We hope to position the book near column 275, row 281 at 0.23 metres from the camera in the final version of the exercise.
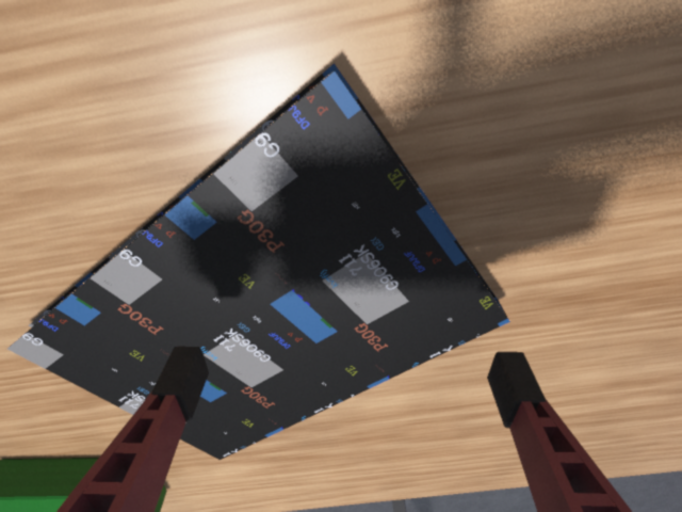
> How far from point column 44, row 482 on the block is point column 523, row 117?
0.338 metres
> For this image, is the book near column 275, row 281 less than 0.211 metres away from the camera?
yes
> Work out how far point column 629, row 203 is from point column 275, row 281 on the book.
0.148 metres
